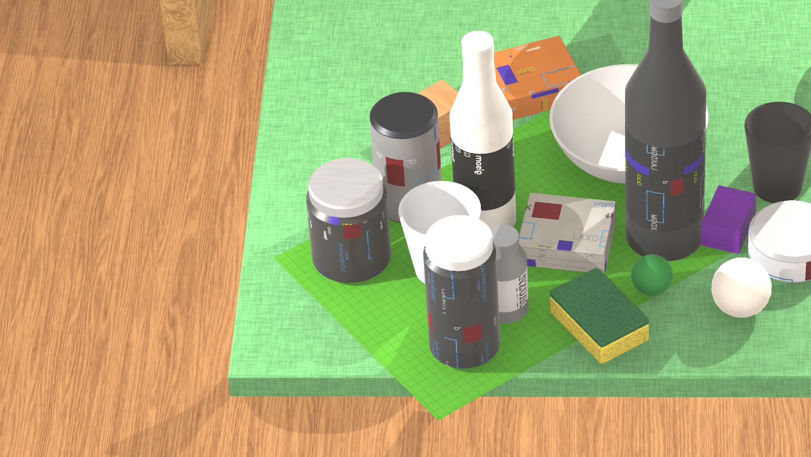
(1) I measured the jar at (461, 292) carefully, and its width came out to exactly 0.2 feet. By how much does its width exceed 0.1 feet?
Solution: 0.1 feet
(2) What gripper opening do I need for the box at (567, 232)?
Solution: 0.3 feet
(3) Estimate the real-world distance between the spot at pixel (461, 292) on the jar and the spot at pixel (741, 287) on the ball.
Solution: 0.8 feet
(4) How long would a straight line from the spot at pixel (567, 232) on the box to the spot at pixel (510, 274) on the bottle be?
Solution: 0.3 feet
